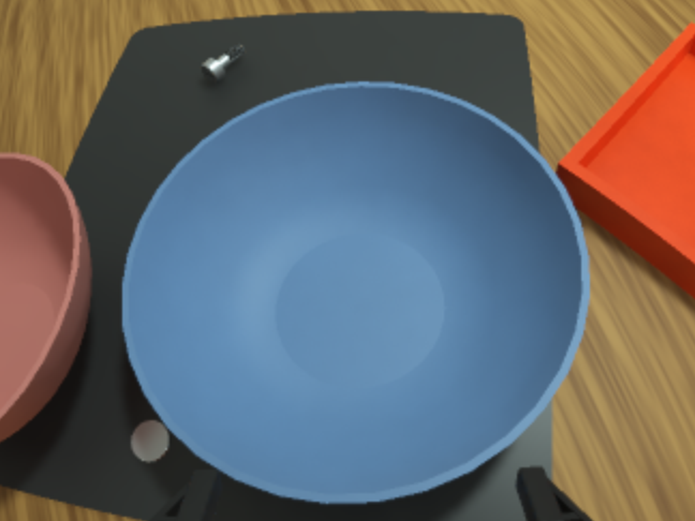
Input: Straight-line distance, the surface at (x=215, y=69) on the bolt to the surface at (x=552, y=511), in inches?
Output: Approx. 11.9 inches
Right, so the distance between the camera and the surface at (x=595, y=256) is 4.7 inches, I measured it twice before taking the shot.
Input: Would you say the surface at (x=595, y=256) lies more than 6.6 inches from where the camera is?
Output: No
